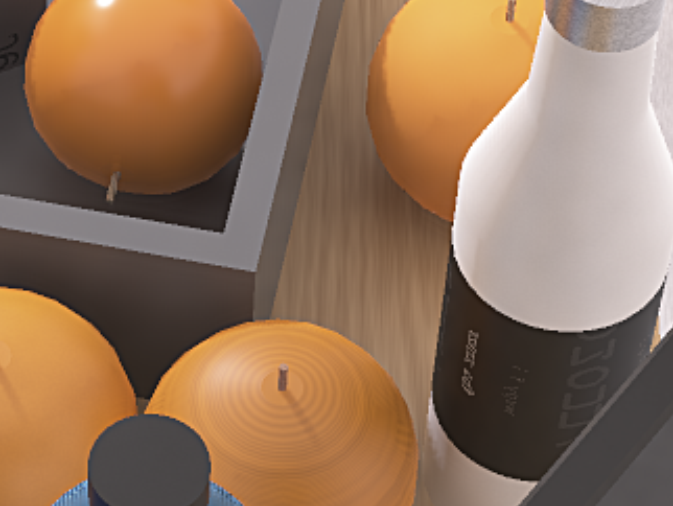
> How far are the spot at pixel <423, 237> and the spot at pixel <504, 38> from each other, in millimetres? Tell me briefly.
I get 81 millimeters.
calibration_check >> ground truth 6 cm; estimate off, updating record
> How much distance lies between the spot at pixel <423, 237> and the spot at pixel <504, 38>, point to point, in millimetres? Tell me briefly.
According to the information above, 60 millimeters.
